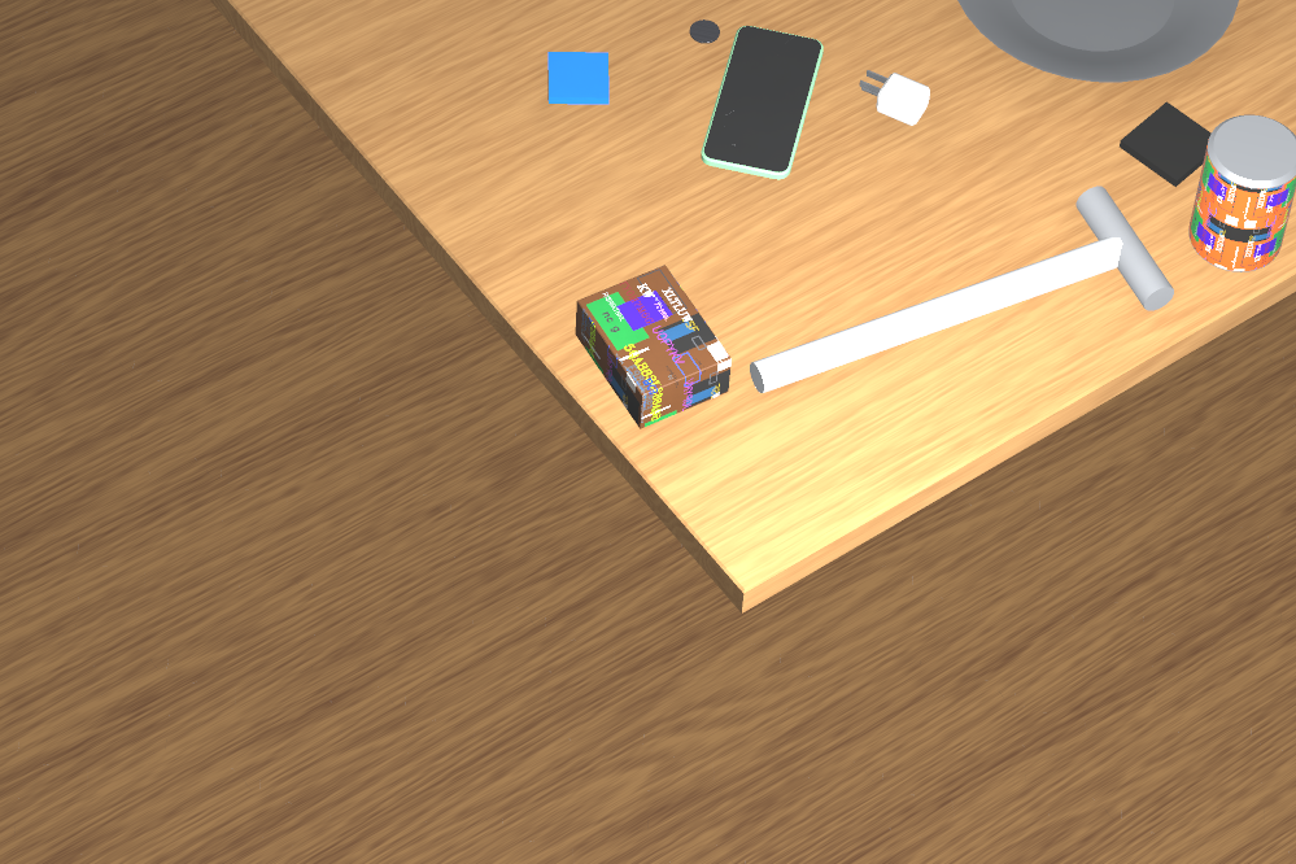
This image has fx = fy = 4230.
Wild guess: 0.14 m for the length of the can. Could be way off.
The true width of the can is 0.07 m.
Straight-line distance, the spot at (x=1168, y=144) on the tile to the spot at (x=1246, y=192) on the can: 0.16 m.
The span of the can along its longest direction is 0.12 m.
